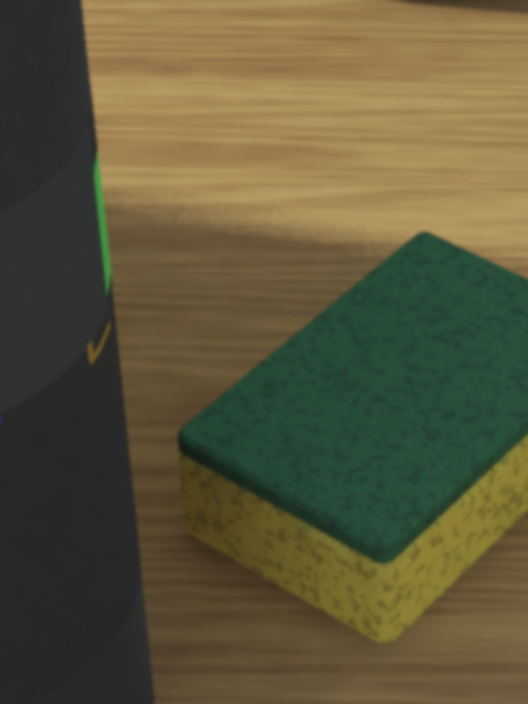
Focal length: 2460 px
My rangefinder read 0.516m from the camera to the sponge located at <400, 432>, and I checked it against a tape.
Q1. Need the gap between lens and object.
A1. 0.516m

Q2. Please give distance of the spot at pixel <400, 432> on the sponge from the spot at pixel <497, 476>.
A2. roughly 0.023m

